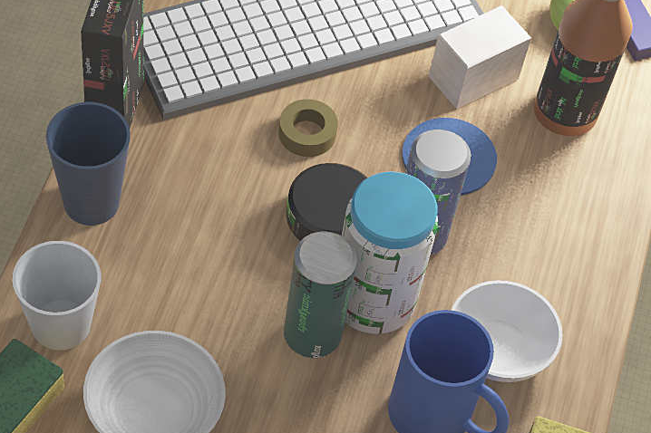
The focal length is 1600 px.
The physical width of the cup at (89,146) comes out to 0.07 m.
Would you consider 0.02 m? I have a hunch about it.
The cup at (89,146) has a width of 0.07 m.
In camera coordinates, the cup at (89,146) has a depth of 1.5 m.
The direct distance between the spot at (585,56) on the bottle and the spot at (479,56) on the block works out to 0.11 m.
